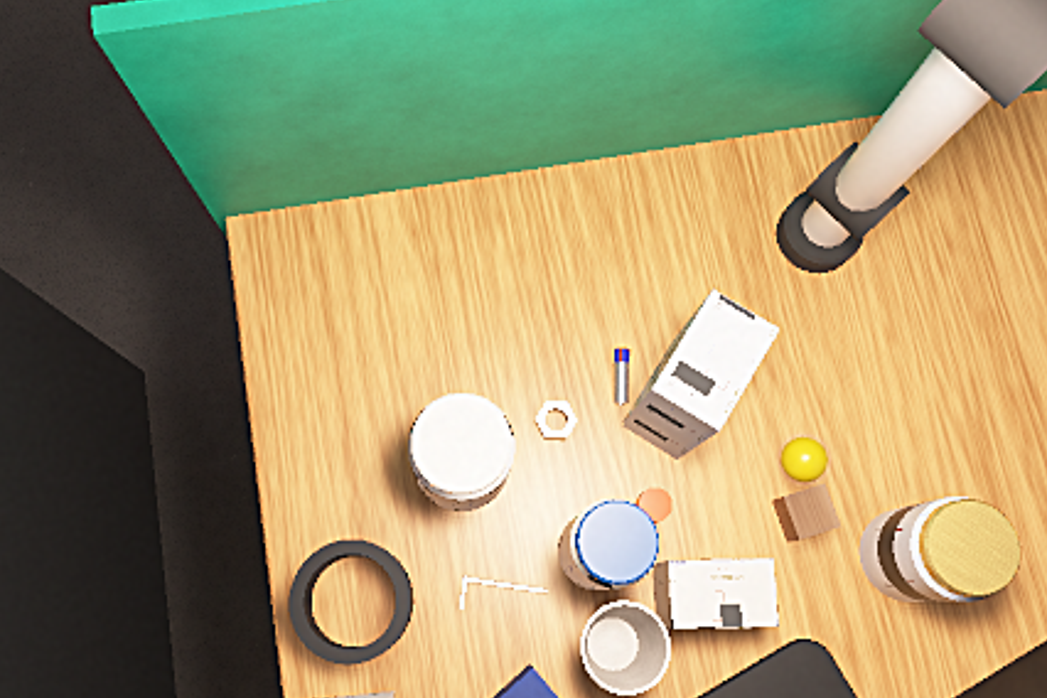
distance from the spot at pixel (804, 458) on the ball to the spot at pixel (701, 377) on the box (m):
0.18
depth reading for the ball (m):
0.94
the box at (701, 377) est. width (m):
0.06
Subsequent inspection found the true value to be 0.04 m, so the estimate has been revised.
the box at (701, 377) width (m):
0.04
